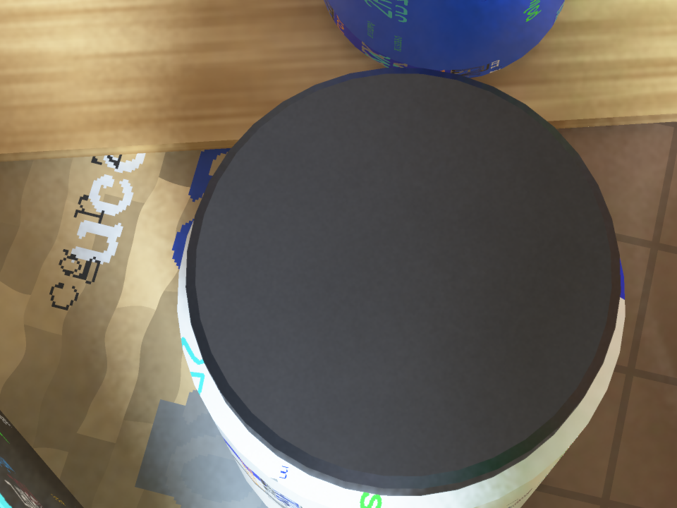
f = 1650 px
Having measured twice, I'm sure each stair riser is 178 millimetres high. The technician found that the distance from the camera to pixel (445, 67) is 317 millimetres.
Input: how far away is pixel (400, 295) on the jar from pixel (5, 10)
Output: 140 millimetres
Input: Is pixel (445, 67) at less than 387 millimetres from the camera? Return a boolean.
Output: true
